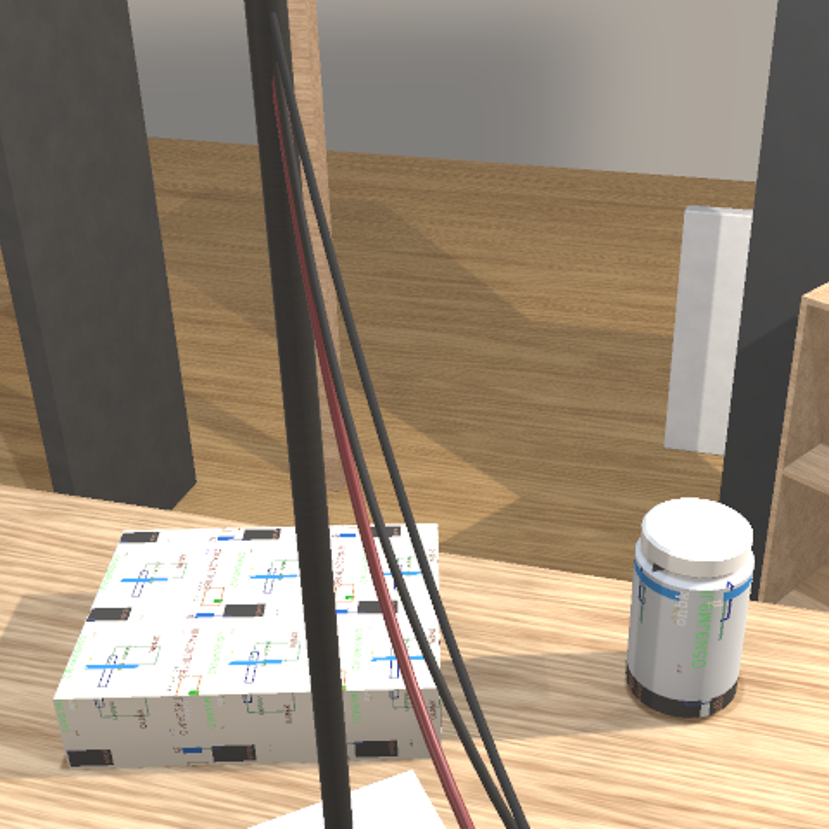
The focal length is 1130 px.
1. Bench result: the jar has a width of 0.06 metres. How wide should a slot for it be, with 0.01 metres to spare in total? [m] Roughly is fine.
0.07 metres.
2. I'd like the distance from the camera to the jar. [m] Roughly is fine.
0.58 metres.
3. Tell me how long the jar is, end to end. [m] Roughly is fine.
0.12 metres.
